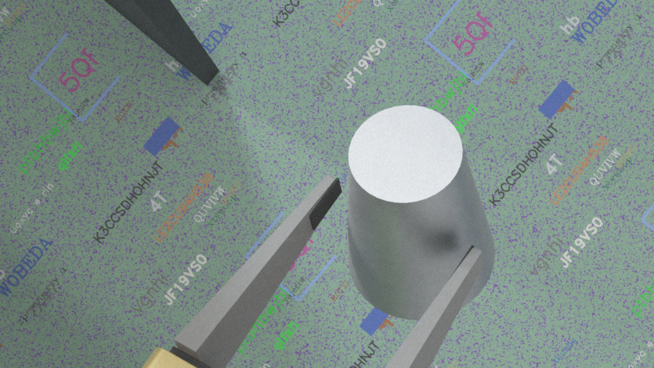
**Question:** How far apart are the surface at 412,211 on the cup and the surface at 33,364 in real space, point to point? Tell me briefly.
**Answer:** About 1013mm apart.

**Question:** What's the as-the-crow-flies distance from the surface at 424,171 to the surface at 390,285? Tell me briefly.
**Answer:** About 76mm.

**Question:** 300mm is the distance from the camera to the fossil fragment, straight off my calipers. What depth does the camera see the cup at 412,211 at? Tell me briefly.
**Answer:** About 749mm from the camera.

